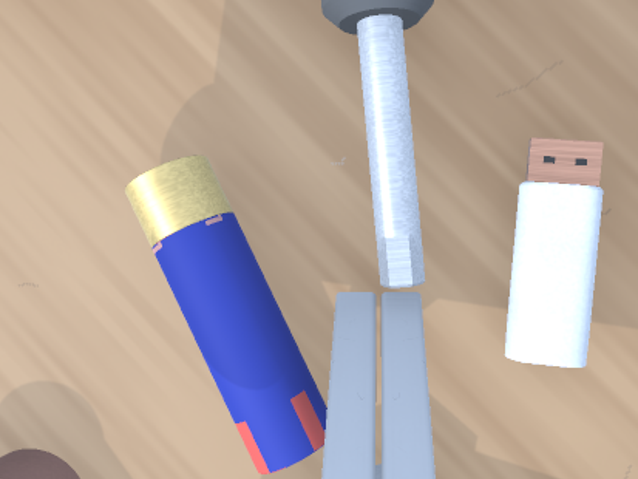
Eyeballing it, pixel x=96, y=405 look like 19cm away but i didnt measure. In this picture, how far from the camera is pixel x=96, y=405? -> 14.7cm
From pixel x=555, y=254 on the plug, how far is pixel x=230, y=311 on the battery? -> 6.5cm
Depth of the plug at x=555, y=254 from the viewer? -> 11.3cm
